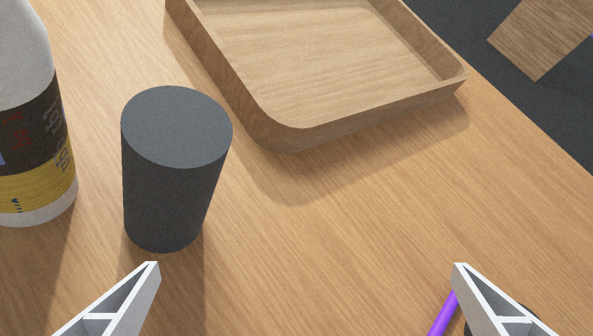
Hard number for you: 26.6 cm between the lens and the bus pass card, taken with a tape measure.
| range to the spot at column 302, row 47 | 33.8 cm |
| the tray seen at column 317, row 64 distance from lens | 33 cm |
